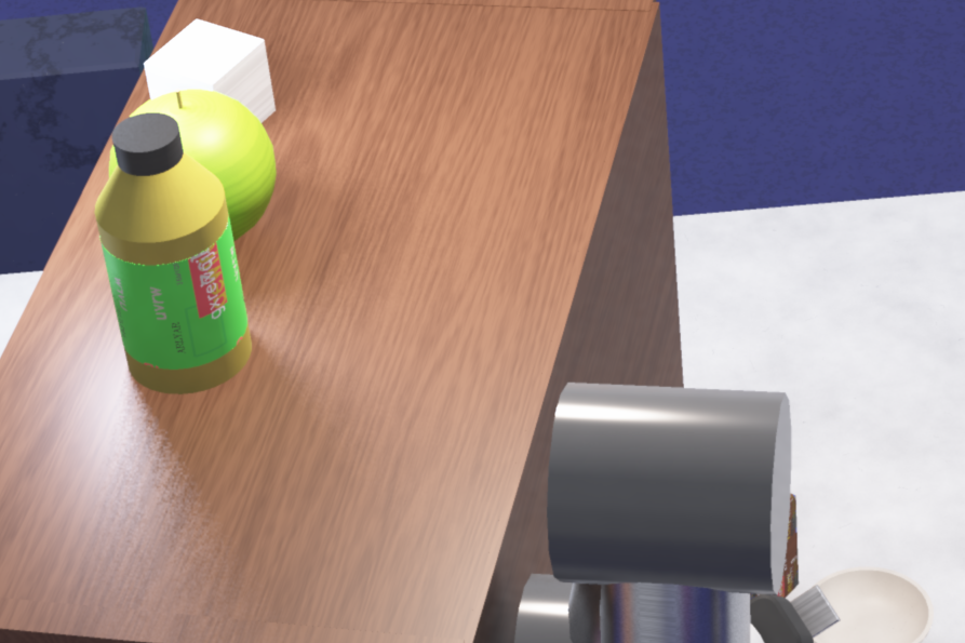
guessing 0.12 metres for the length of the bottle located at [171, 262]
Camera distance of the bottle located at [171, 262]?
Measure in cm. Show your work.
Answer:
True span ~ 13.4 cm
Edge pixels: (141, 114), (197, 392)
Span in the image = sqrt((197 - 141)**2 + (392 - 114)**2) = 284 px
Focal length ~ 3020 px
Depth = focal length * true span / span in the image = 3020 * 13.4 / 284 = 142.5 cm
